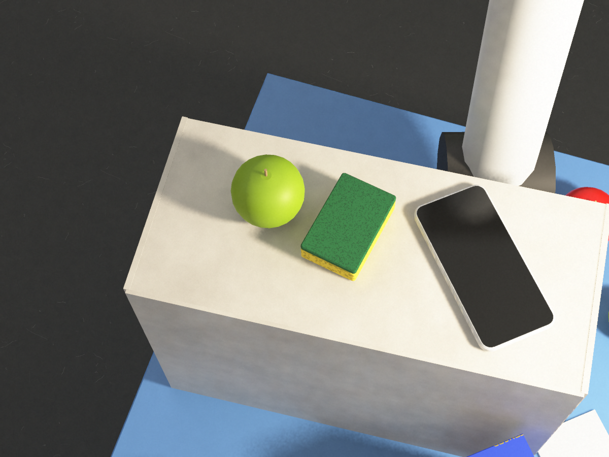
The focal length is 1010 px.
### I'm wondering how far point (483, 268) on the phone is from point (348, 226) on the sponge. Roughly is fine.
13 centimeters

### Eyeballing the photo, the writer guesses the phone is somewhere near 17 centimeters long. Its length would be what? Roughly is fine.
16 centimeters

